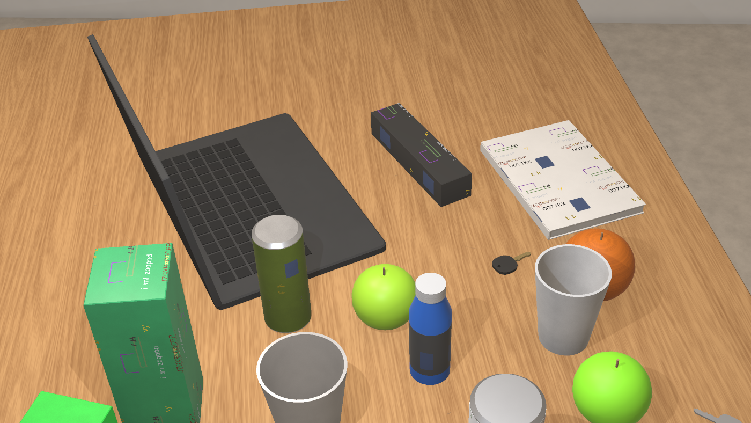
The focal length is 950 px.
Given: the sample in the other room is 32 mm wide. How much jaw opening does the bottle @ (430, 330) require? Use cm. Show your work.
Distance ≈ 94.8 cm
Edges: (409, 328), (451, 328)
Apparent span = 451 - 409 = 42 px
Actual span = distance · apparent span / focal length = 94.8 · 42 / 950 = 4.2 cm
